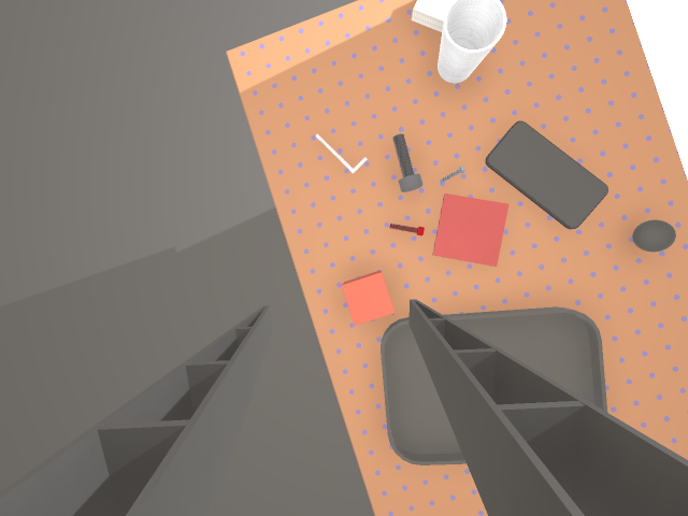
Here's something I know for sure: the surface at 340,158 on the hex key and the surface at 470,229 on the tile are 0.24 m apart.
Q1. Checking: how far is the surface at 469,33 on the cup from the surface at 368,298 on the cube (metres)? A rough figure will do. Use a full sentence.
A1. From the surface at 469,33 on the cup to the surface at 368,298 on the cube it is 0.42 m.

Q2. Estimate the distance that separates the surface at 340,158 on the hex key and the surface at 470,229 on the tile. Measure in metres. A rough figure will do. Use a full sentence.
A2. The vector from the surface at 340,158 on the hex key to the surface at 470,229 on the tile has a length of 0.24 m.

